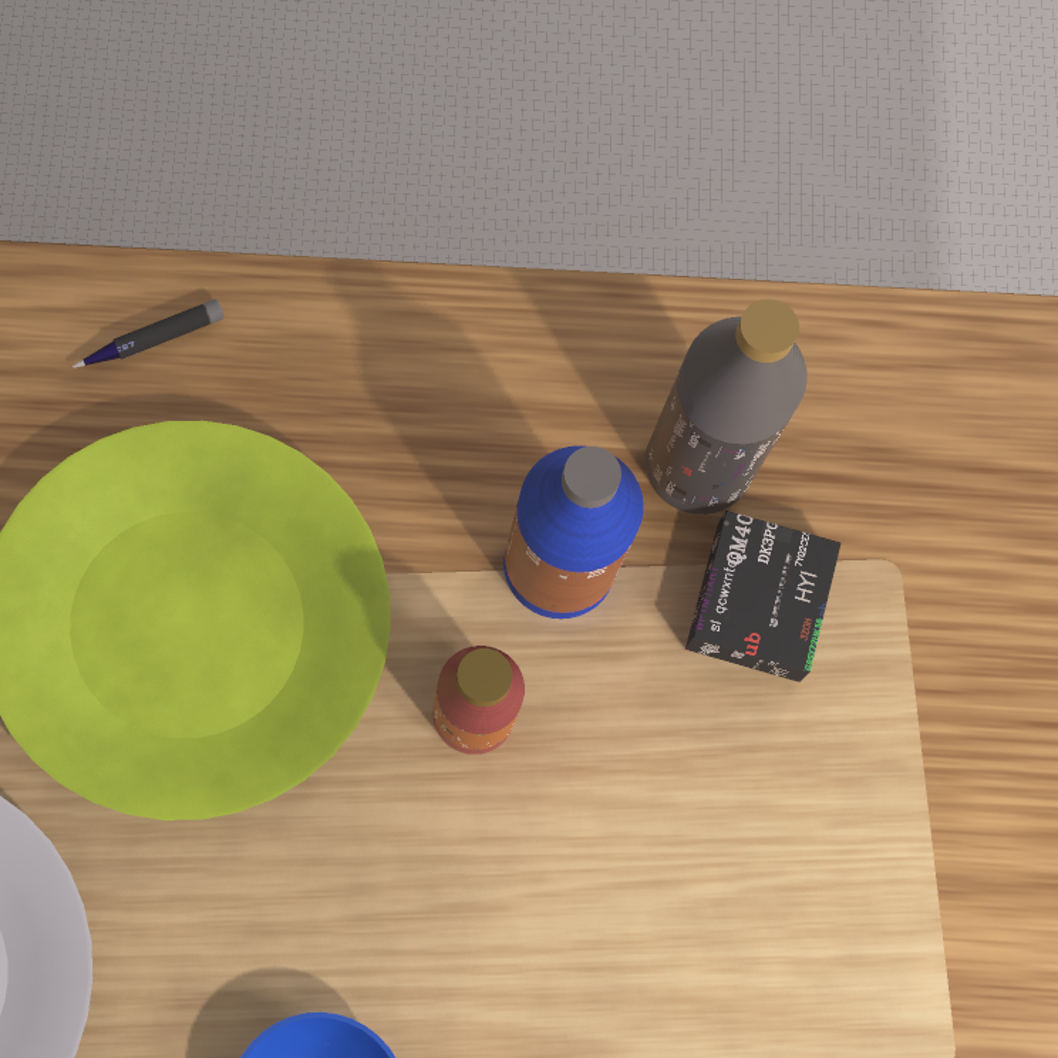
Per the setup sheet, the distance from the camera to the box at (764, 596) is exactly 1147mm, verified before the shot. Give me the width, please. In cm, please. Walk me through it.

Depth = 114.7 cm, as given
Opposite edges: (702, 580), (824, 612)
Apparent span = sqrt((824 - 702)^2 + (612 - 580)^2) = 126 px
Focal length: about 1940 px
True span = depth * apparent span / focal length = 114.7 * 126 / 1940 = 7.4 cm
